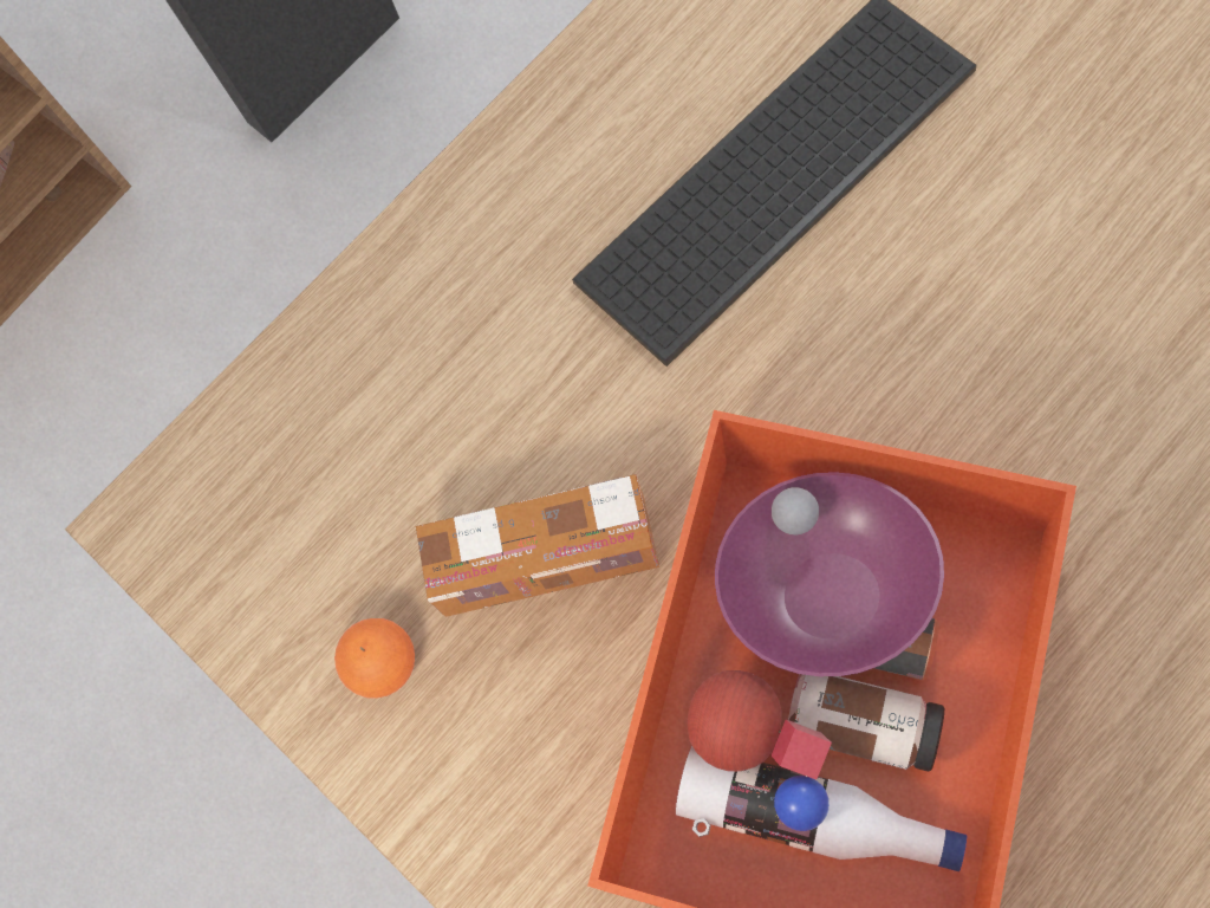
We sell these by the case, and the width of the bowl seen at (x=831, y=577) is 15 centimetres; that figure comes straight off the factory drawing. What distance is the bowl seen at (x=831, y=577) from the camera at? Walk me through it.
Real span = 15.0 cm, as given
Endpoints: (715, 574), (943, 574)
Apparent span = 943 - 715 = 228 px
Focal length ≈ 1420 px
Distance from the camera = focal length * real span / apparent span = 1420 * 15.0 / 228 = 93.4 cm
